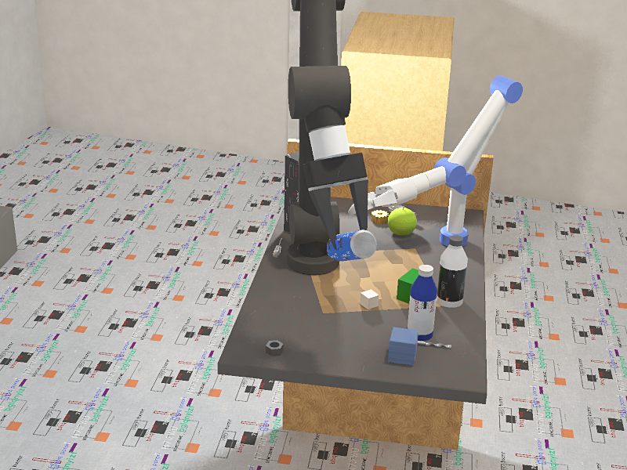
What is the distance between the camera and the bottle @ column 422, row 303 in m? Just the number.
1.99
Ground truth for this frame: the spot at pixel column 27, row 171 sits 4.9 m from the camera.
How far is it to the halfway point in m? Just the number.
2.45
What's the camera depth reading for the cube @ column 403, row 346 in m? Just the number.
1.93
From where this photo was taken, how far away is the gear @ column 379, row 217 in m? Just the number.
2.52
